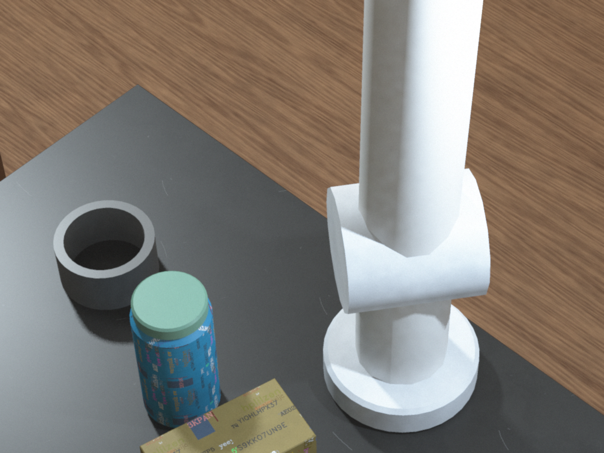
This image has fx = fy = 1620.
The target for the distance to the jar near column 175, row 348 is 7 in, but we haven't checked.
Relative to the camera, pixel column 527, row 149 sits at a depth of 115 in.
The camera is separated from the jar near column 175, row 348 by 52 in.
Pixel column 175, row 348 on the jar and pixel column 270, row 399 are 4 in apart.
